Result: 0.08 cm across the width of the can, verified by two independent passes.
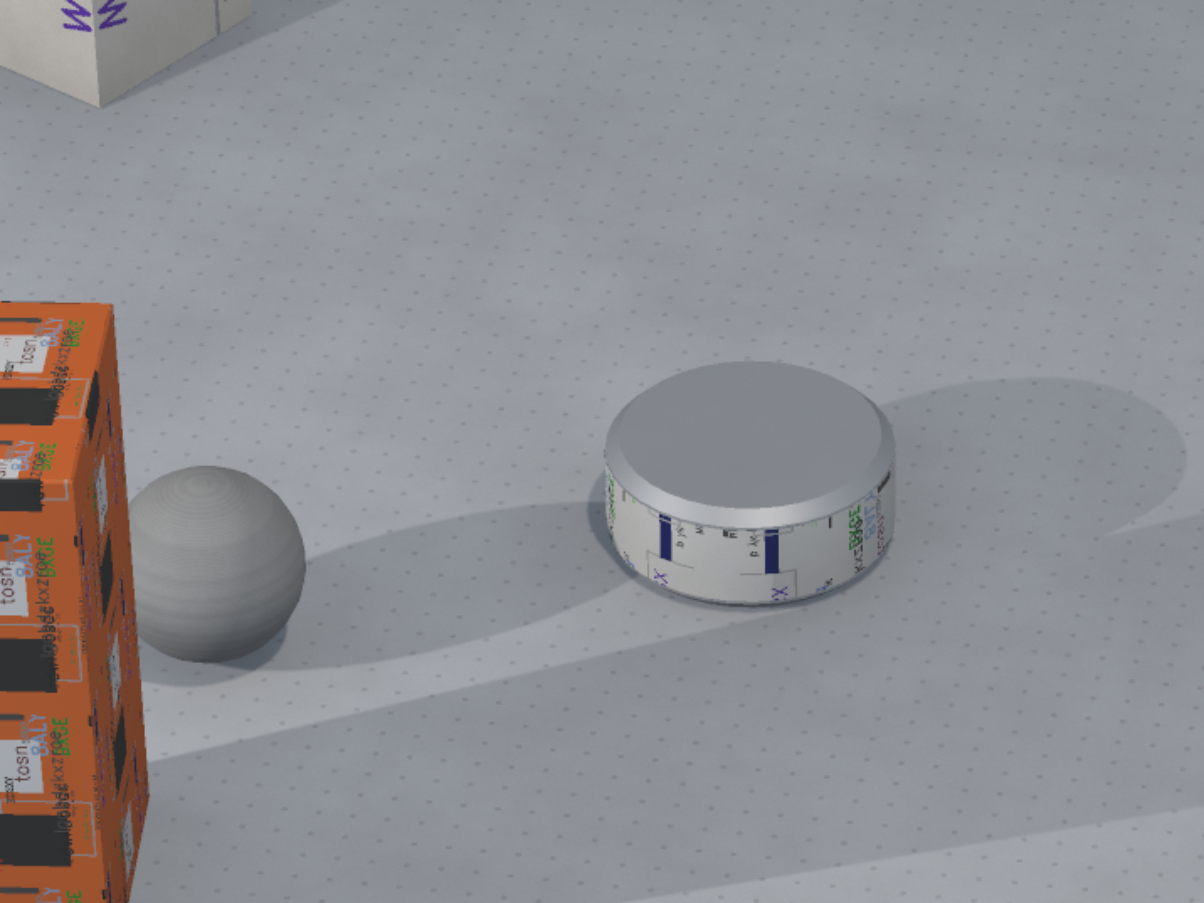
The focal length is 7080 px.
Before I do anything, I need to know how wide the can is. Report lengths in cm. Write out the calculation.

0.08 cm can't be right, so I'll go by the picture.
Distance ≈ 205.6 cm
Endpoints: (606, 484), (895, 484)
Size in the image = 895 - 606 = 289 px
True size = distance × size in the image / focal length = 205.6 × 289 / 7080 = 8.4 cm
